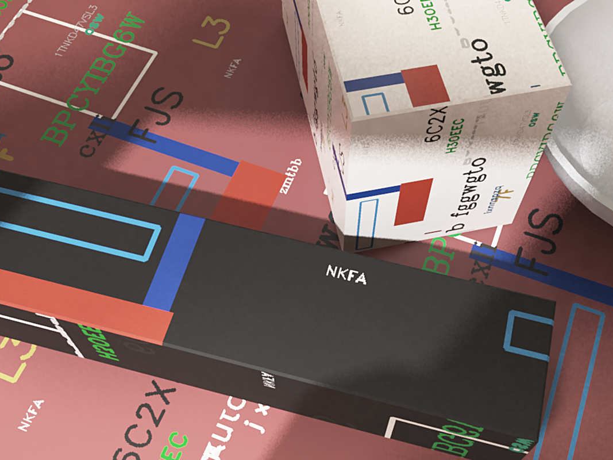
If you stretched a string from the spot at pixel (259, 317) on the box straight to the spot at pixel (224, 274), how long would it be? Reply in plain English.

Straight-line distance, the spot at pixel (259, 317) on the box to the spot at pixel (224, 274): 18 millimetres.

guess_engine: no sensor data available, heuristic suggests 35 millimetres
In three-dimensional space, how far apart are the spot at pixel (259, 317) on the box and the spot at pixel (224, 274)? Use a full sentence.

Going straight from the spot at pixel (259, 317) on the box to the spot at pixel (224, 274) covers 18 millimetres.

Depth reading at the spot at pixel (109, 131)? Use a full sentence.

The range from the camera to the spot at pixel (109, 131) is 316 millimetres.

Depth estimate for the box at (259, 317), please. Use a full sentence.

The box at (259, 317) has a depth from the camera of 236 millimetres.

